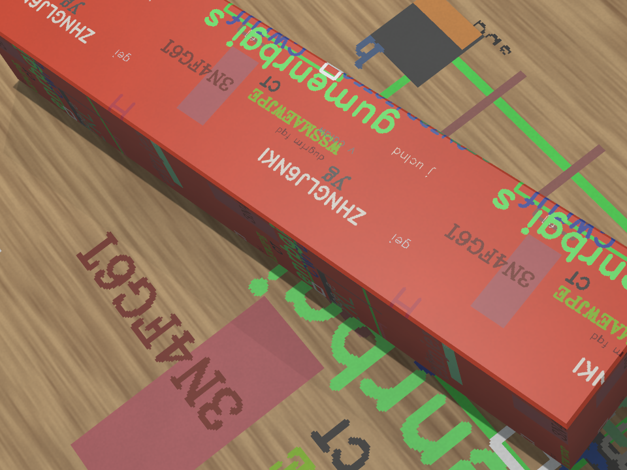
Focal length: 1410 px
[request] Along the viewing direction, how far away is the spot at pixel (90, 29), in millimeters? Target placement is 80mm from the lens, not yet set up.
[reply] 388 mm
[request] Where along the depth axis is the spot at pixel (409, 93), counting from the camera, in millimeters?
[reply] 401 mm
